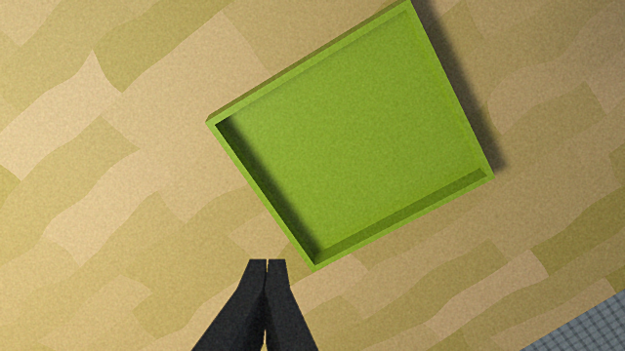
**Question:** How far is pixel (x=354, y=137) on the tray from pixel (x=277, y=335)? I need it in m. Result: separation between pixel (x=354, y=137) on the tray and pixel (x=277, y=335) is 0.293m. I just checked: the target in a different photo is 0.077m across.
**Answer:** 0.293m

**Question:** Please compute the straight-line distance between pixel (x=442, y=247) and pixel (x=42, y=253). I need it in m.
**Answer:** about 0.36m

